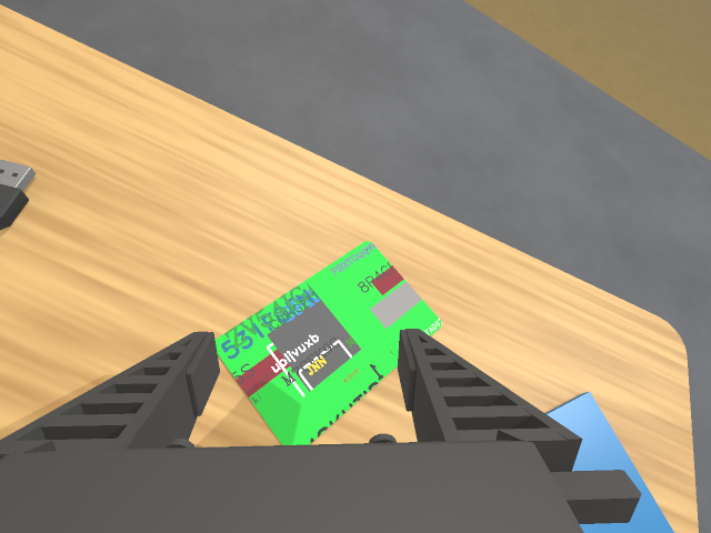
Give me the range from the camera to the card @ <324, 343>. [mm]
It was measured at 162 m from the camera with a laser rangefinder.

I think there's been a mix-up: it looks like 162mm, not 162 m.

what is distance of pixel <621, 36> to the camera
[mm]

Approximately 1696mm

